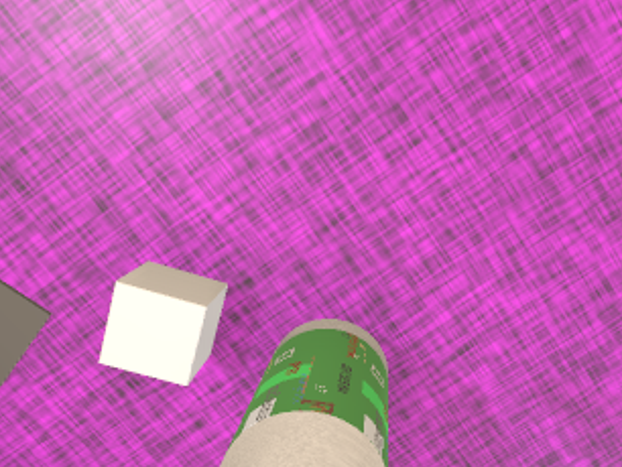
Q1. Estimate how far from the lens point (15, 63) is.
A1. Roughly 31.3cm.

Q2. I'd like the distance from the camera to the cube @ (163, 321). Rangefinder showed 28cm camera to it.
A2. 28cm.

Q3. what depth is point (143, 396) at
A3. Roughly 33cm.

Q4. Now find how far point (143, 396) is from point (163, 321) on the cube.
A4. Roughly 6.9cm.

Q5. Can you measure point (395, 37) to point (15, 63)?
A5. Roughly 16.3cm.

